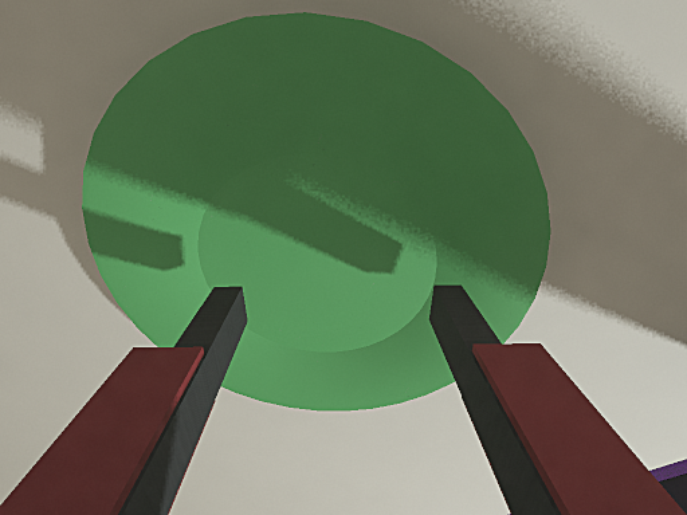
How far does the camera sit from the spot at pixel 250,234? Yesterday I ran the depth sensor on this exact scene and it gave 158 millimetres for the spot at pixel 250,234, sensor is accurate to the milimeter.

158 millimetres

